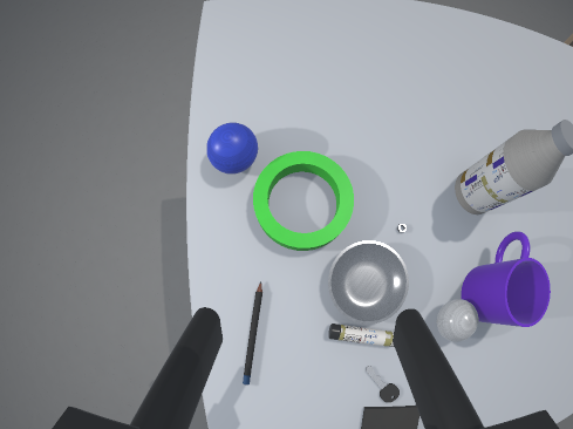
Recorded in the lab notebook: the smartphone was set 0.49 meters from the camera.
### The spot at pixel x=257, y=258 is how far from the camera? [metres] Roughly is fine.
roughly 0.33 meters

